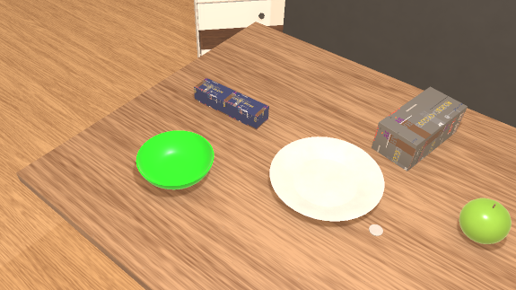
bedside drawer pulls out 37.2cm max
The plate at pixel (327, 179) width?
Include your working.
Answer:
Distance from the camera ≈ 91.5 cm
Edges: (270, 174), (383, 183)
Span in pixels = sqrt((383 - 270)^2 + (183 - 174)^2) = 113 px
Focal length ≈ 460 px
Physical span = distance from the camera * span in pixels / focal length = 91.5 * 113 / 460 = 22.5 cm
